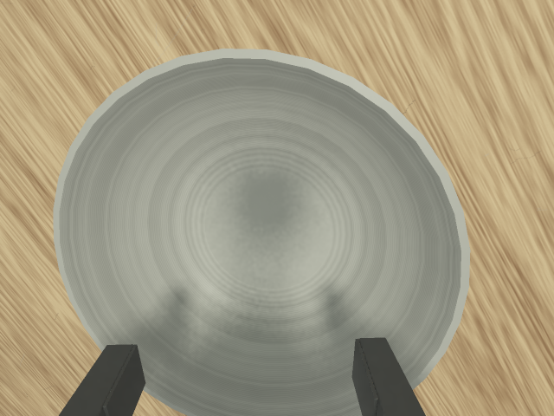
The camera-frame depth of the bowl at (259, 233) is 190 mm.
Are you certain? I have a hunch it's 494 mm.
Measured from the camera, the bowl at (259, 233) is 190 mm away.
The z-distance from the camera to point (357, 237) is 176 mm.
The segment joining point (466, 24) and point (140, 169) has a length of 165 mm.
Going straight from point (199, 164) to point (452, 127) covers 129 mm.
